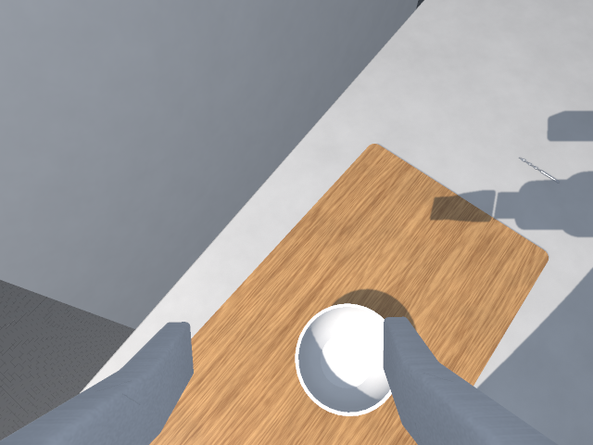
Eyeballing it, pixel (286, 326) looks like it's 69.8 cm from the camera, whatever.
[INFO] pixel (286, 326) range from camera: 39.7 cm.
